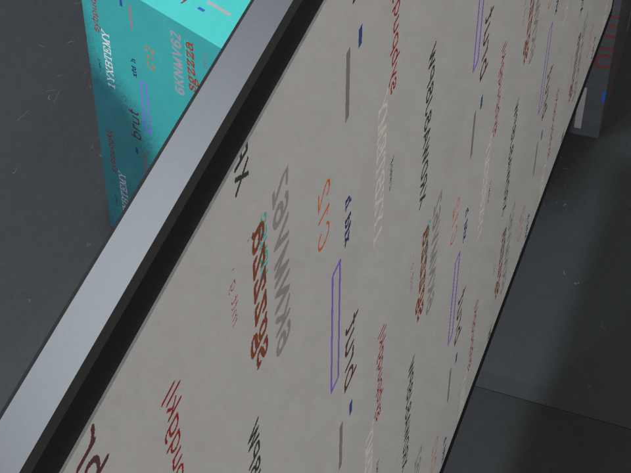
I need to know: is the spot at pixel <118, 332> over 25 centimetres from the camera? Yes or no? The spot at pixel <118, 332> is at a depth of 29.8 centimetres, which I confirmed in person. Yes.
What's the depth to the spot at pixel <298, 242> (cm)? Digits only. 40.5
